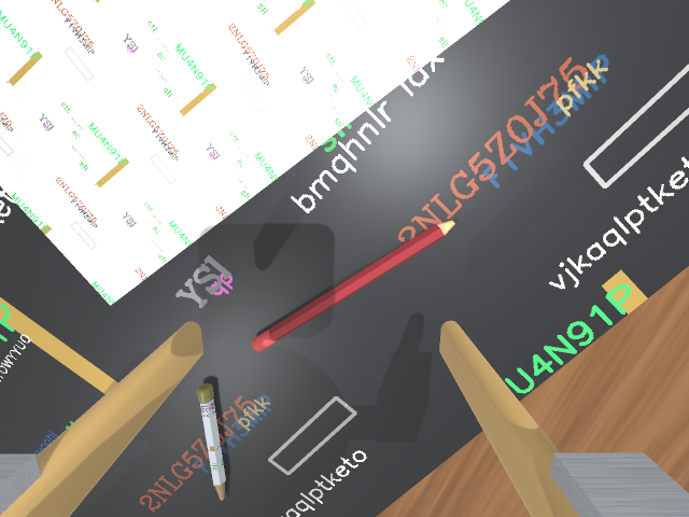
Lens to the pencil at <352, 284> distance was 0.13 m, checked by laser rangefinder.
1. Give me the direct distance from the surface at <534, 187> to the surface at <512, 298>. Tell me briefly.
0.048 m
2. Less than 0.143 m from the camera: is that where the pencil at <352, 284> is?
Yes.
